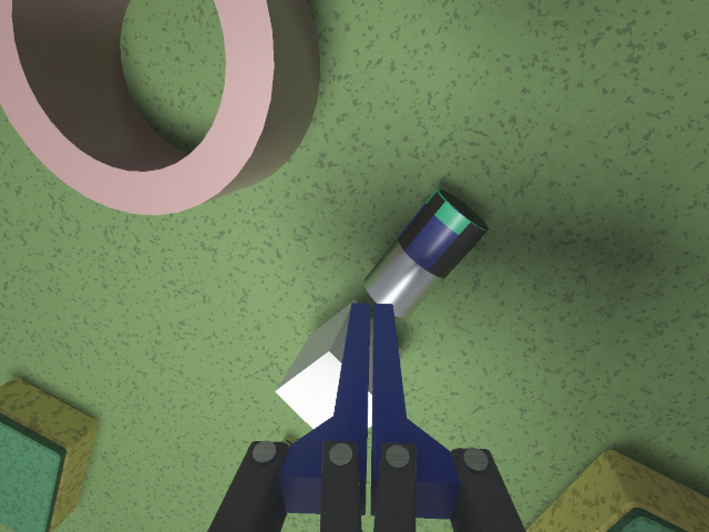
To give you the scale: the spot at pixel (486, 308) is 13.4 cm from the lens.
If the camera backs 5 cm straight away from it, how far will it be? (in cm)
That would be 18.4 cm.
